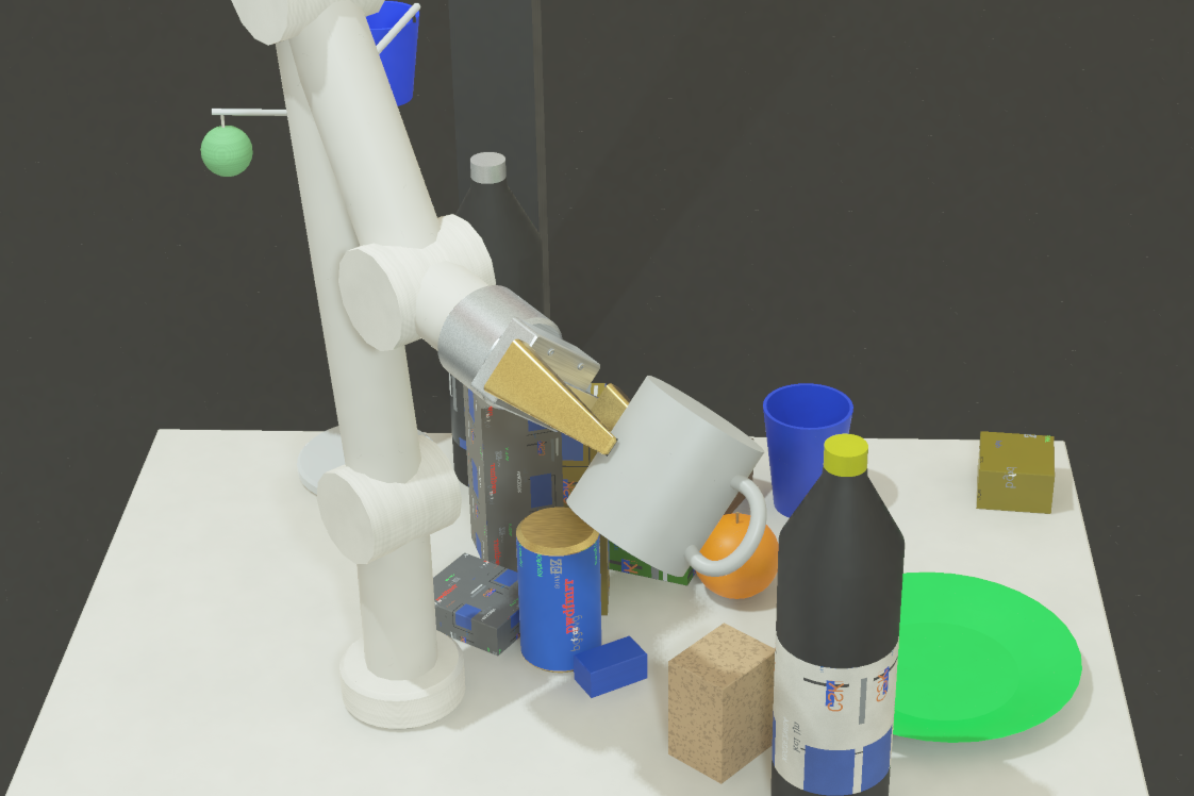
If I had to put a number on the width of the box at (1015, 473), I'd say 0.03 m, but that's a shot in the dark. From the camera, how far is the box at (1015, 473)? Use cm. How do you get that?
Actual size ≈ 6.7 cm
Edges: (977, 469), (1053, 475)
Apparent size = √((1053 − 977)² + (475 − 469)²) = 76 px
Focal length ≈ 2260 px
Distance from the camera = focal length × actual size / apparent size = 2260 × 6.7 / 76 = 199.2 cm
